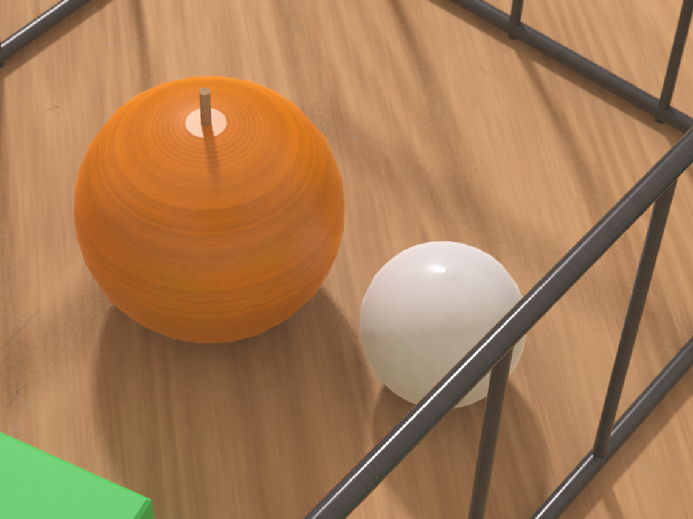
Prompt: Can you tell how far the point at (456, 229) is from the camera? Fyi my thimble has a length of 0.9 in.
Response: 18 in.

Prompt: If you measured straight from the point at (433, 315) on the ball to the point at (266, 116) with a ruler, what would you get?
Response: Roughly 2.4 in in a straight line.

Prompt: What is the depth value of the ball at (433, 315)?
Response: About 15.5 in from the camera.

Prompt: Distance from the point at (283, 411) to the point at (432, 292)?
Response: About 2 in apart.

